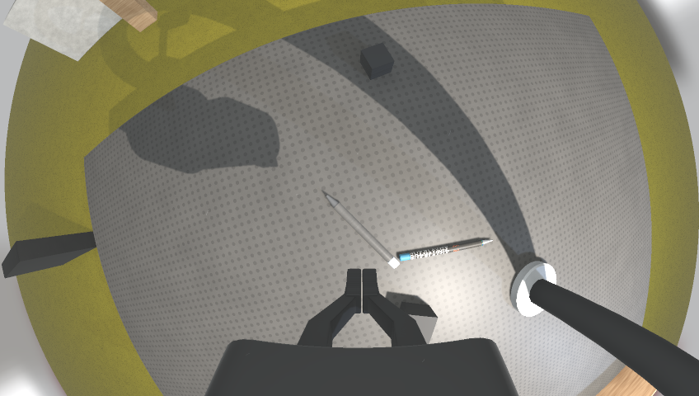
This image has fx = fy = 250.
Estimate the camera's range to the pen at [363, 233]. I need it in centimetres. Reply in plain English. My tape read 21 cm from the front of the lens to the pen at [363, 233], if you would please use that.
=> It's 21 cm away.
